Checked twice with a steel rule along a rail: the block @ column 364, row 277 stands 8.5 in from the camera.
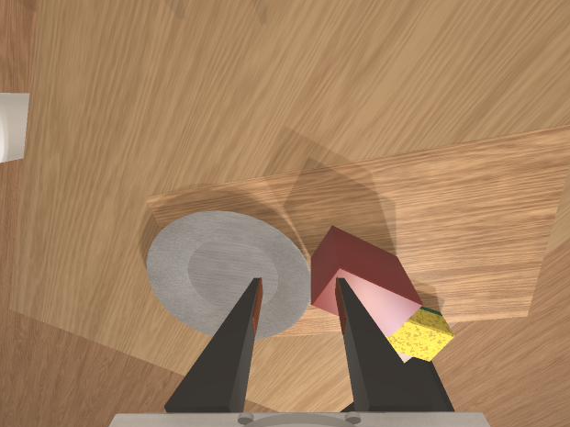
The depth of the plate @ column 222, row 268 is 12.8 in.
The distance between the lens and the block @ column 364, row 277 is 8.5 in.
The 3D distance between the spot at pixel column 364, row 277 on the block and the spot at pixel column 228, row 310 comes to 9 in.
